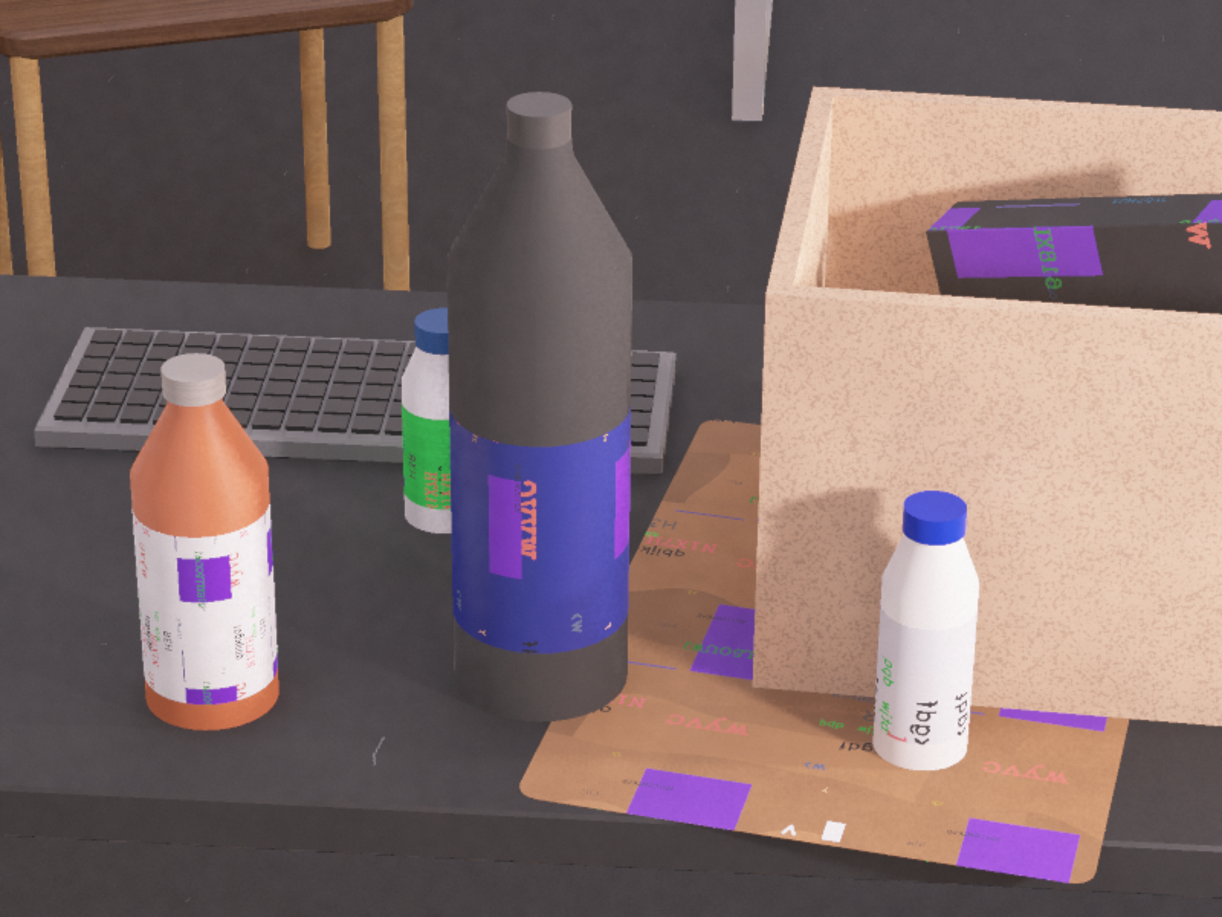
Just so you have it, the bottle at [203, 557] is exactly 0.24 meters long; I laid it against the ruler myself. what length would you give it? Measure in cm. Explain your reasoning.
Physical size ≈ 24.0 cm (from the question)
Answer: 24.0 cm
